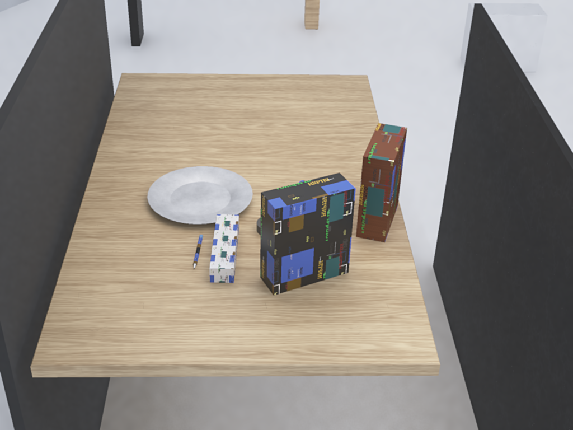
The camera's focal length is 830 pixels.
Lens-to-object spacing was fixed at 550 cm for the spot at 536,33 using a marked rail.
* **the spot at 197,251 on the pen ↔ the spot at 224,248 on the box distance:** 10 cm
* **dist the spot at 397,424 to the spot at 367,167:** 125 cm
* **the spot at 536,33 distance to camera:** 550 cm
